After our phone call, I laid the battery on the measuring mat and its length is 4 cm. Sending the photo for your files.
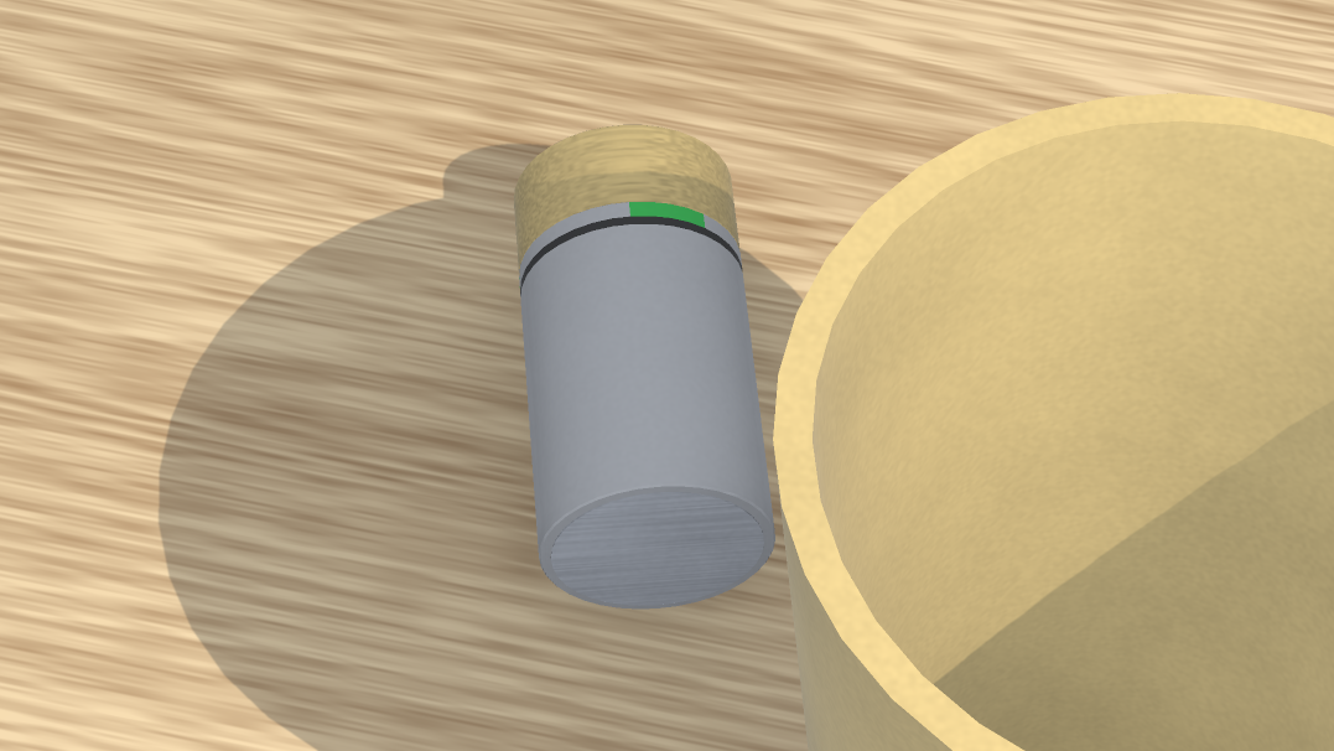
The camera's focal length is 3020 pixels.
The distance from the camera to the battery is 24 cm.
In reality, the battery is 2 cm wide.
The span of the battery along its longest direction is 4 cm.
